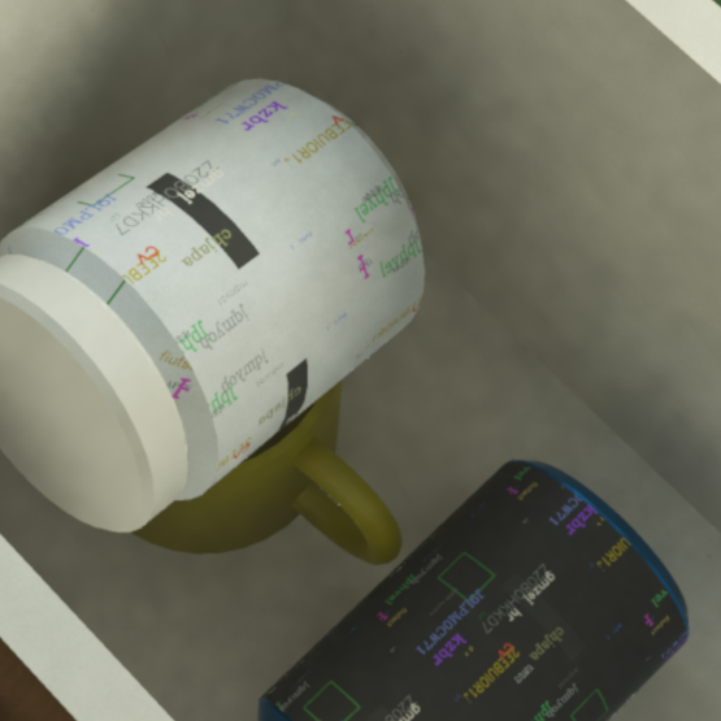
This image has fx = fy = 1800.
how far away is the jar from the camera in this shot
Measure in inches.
16 inches
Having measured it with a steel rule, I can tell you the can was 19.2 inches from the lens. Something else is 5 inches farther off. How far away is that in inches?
24.2 inches
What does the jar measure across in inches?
3 inches
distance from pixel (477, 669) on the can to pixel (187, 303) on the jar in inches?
5.7 inches
